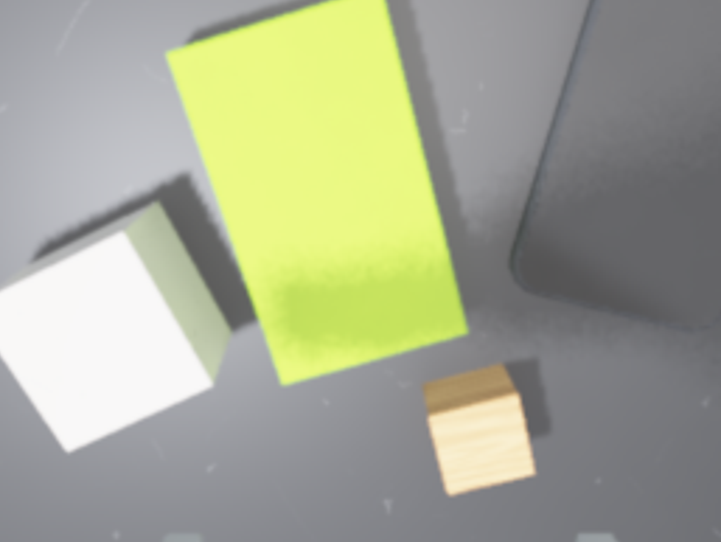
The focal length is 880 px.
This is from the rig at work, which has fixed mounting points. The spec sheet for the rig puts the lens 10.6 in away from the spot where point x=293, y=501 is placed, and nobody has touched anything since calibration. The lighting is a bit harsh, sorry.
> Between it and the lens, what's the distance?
No need to estimate: it's 10.6 in.
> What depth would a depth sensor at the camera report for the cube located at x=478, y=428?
9.3 in from the camera.
